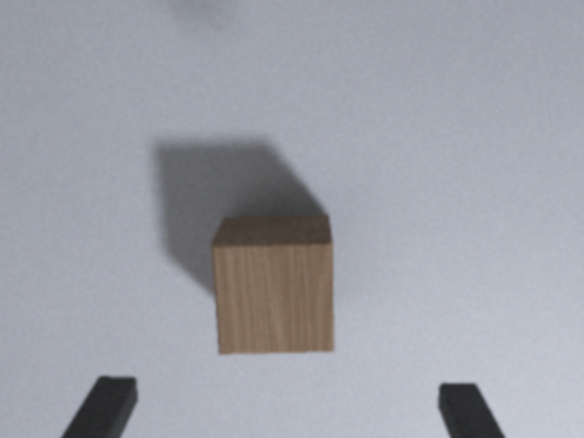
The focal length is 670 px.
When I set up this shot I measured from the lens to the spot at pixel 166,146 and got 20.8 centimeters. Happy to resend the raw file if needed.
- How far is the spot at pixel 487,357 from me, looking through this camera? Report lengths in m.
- About 0.222 m.
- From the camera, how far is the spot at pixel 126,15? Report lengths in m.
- About 0.2 m.
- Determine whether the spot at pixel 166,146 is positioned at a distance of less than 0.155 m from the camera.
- No.
